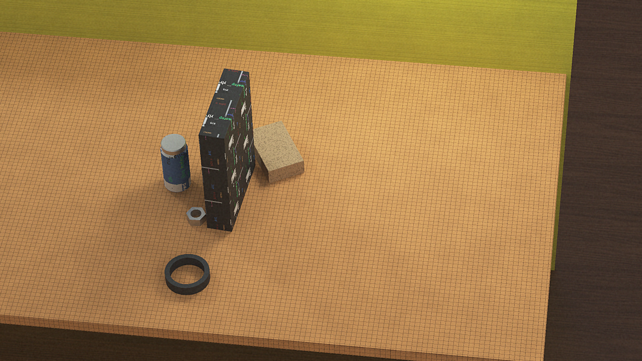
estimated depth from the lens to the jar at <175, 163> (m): 4.72
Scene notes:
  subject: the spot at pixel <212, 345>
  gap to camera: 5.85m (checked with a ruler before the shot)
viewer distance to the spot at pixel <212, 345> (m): 5.85
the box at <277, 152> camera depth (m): 5.22
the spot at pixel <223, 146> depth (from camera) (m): 4.89
